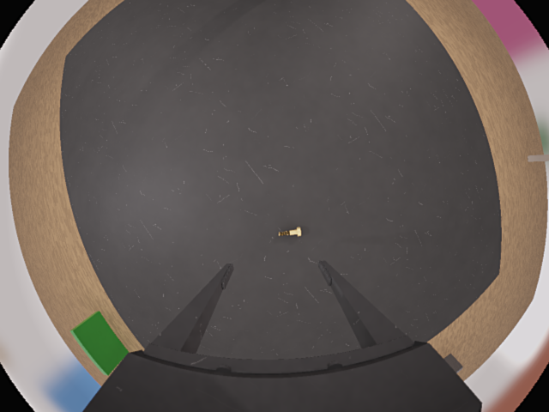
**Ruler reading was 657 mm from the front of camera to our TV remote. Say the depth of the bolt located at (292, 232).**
Approximately 242 mm.

